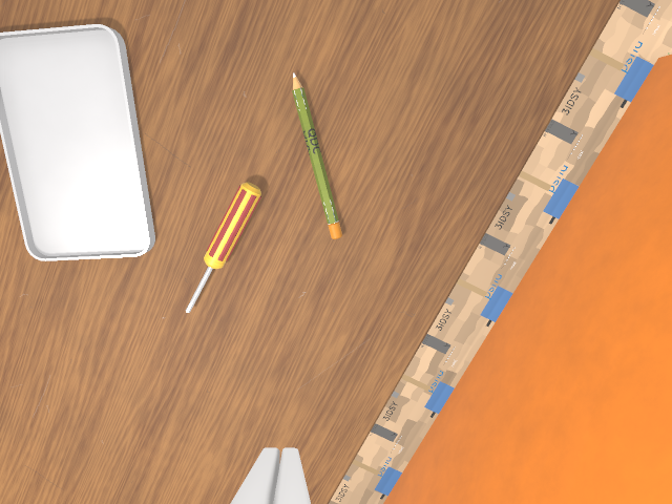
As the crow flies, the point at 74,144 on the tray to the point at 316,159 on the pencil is 20 cm.
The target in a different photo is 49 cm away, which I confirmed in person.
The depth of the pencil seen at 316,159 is 37.3 cm.
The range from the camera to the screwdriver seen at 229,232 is 38.2 cm.
